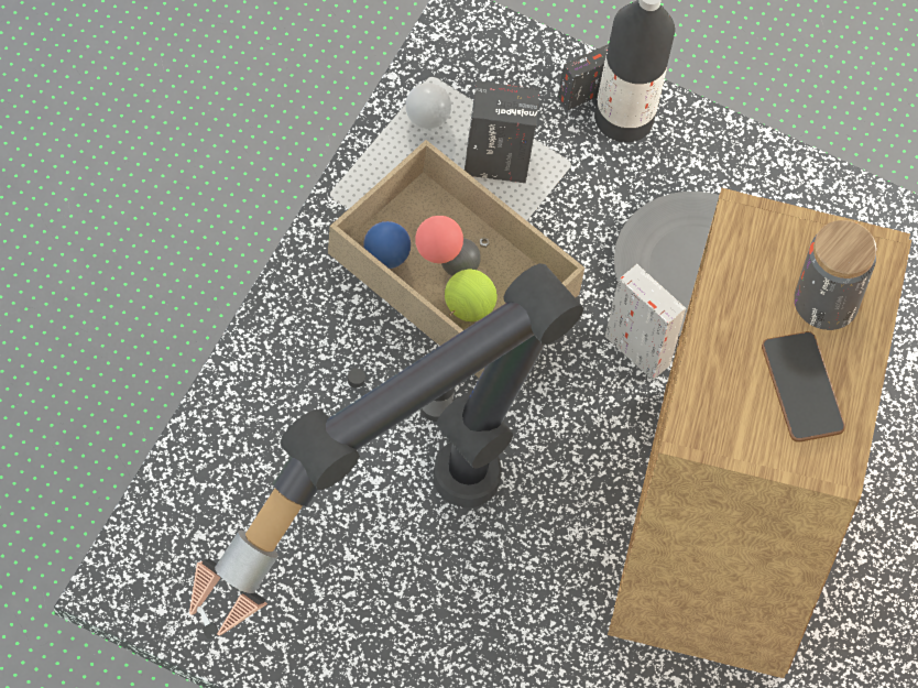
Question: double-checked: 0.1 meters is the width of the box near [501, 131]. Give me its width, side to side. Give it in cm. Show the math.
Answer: True size ≈ 10.0 cm (your figure)
There's nothing to calculate: the width is 10.0 cm.
